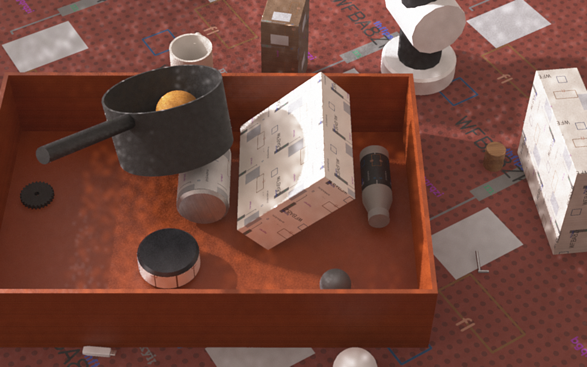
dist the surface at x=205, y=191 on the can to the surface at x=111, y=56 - 0.41 m
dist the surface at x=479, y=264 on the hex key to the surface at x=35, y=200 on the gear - 0.64 m
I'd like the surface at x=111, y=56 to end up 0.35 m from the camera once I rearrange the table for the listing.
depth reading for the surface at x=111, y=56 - 1.85 m
